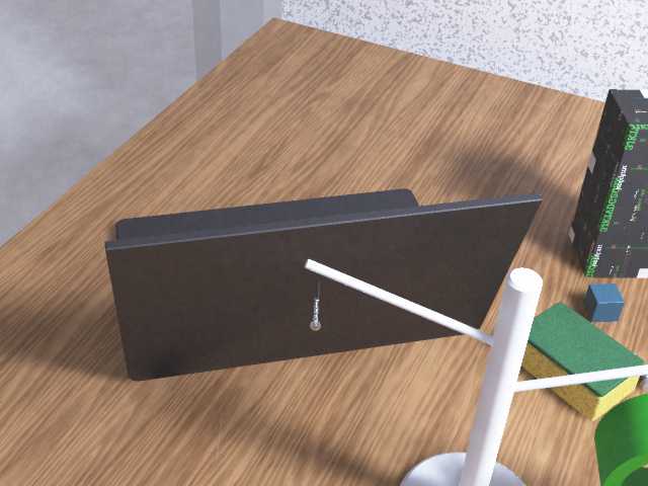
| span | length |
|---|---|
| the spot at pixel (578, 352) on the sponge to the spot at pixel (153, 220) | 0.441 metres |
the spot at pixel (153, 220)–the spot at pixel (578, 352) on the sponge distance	0.441 metres.
